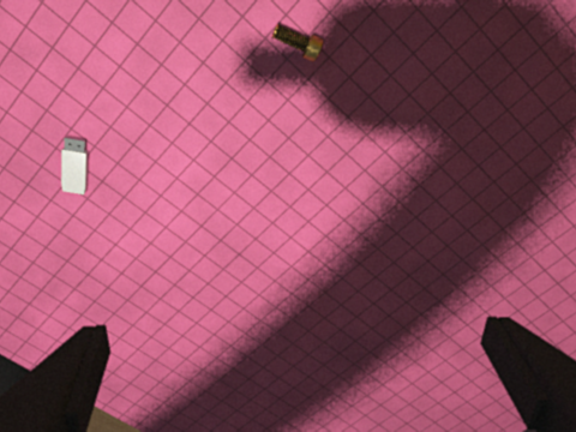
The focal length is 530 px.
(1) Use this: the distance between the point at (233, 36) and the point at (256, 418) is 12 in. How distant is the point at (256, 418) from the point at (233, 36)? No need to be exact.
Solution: 12 in
